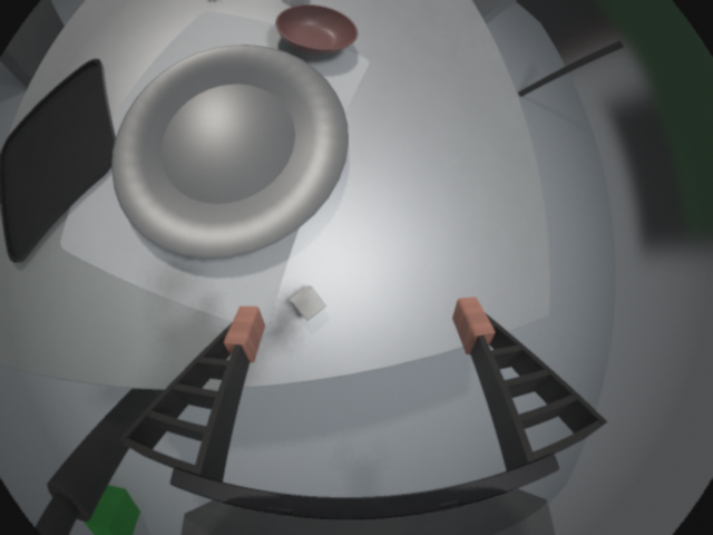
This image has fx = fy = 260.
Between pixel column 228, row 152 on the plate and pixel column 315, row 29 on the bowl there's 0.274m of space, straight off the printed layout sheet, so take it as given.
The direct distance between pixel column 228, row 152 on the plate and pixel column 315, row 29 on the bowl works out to 0.274m.
